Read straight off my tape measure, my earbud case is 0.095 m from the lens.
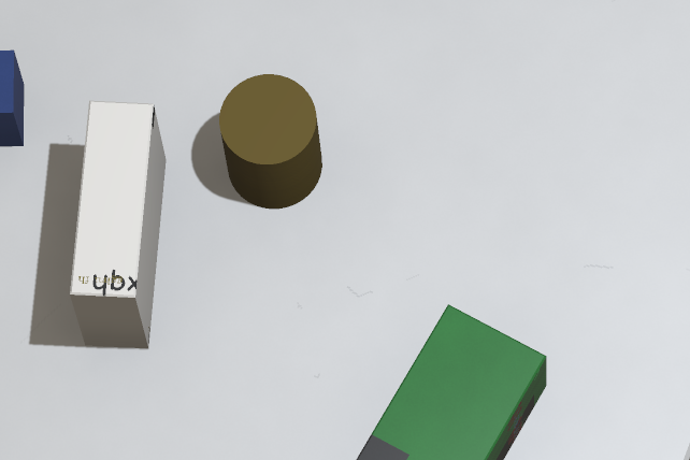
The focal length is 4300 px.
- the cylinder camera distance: 1.82 m
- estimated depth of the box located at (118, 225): 1.79 m
